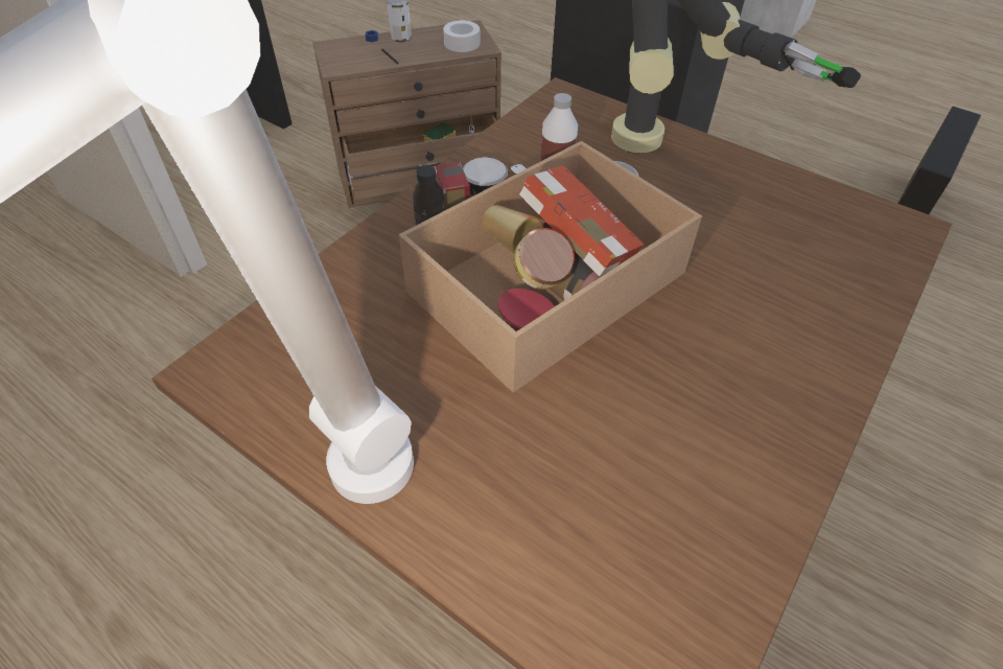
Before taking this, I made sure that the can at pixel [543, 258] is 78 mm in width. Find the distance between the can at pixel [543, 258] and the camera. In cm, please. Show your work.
True size = 7.8 cm (your figure)
Edges: (522, 280), (565, 237)
Apparent size = sqrt((565 - 522)^2 + (280 - 237)^2) = 61 px
Focal length ≈ 670 px
Depth = focal length * true size / apparent size = 670 * 7.8 / 61 = 85.7 cm
